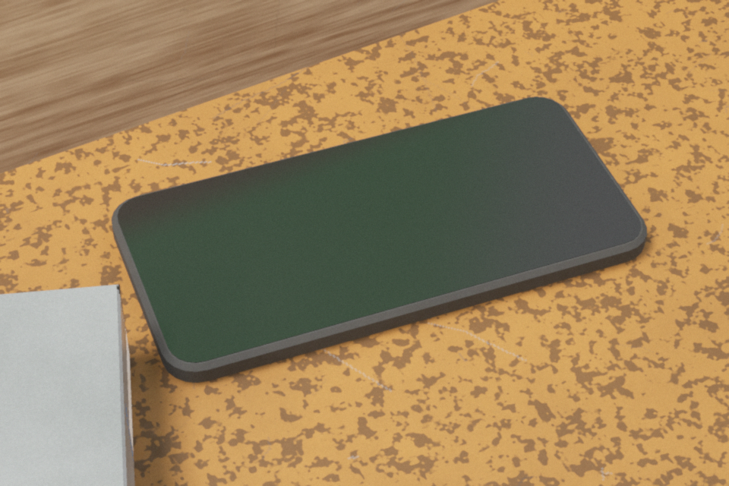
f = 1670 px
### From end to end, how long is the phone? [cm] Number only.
15

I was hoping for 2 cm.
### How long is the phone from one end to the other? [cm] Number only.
15

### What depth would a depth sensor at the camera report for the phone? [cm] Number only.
51

